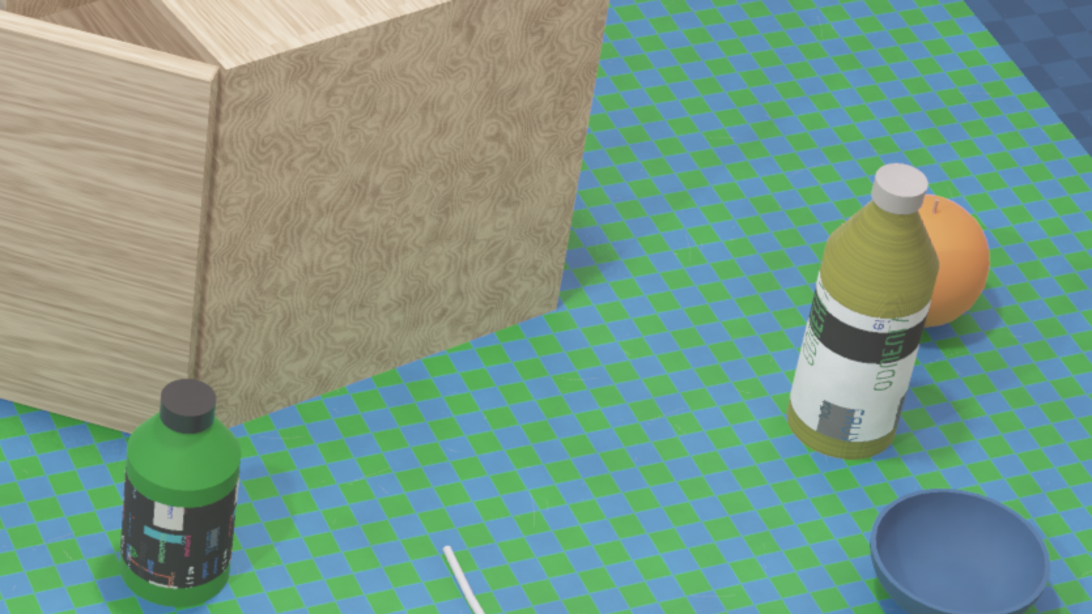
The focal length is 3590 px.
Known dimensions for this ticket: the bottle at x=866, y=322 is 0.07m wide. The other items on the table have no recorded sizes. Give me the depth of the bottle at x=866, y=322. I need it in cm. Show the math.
True size: about 7.0 cm (your figure)
Edges: (814, 297), (923, 324)
Size in the image = sqrt((923 - 814)^2 + (324 - 297)^2) = 112 px
Depth = focal length * true size / size in the image = 3590 * 7.0 / 112 = 224.4 cm
